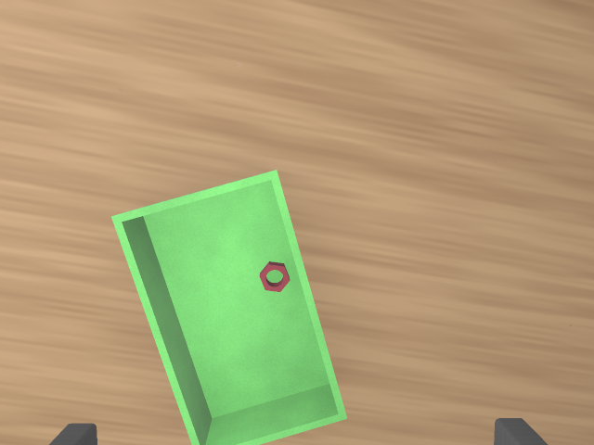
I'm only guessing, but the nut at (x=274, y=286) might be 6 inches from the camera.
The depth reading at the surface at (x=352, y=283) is 8 inches.
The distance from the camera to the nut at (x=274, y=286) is 8 inches.
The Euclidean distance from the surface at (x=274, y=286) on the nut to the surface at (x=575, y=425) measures 7 inches.
